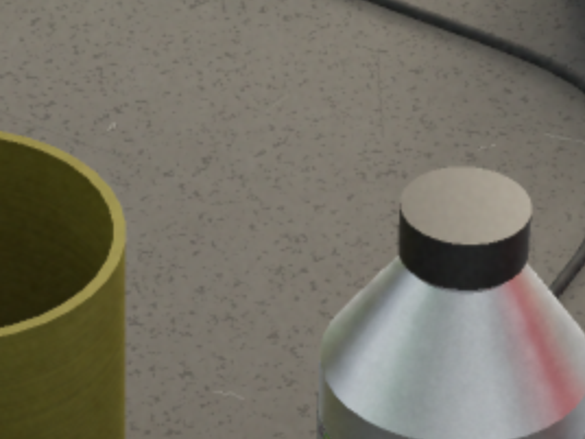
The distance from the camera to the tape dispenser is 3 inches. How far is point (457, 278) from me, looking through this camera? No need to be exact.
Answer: 38 inches
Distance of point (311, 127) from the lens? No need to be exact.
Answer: 49 inches
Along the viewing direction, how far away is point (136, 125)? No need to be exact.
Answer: 49 inches
